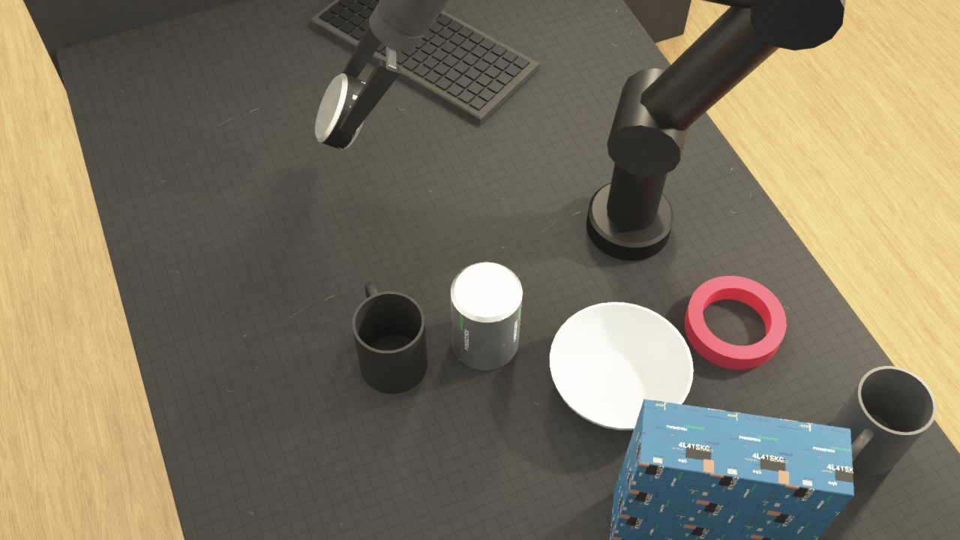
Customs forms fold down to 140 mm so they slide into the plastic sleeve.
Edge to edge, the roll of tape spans 106 mm.
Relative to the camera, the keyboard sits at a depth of 1338 mm.
